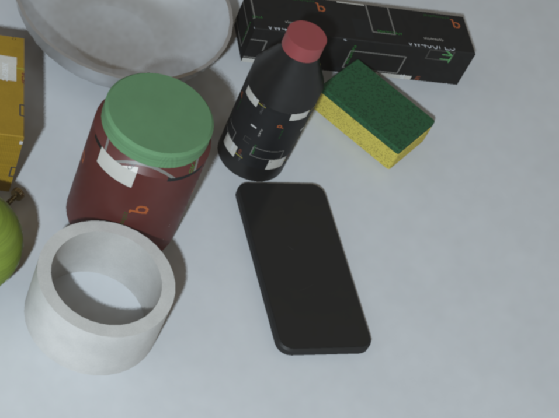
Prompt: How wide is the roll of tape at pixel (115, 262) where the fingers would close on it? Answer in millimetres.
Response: I'd say 92 mm.

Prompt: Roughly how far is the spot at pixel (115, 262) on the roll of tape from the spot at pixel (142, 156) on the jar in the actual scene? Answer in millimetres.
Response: I get 98 mm.

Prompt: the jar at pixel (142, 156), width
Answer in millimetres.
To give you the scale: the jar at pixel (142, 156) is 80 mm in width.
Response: 80 mm wide.

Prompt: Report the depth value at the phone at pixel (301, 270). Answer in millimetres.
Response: It's 1034 mm away.

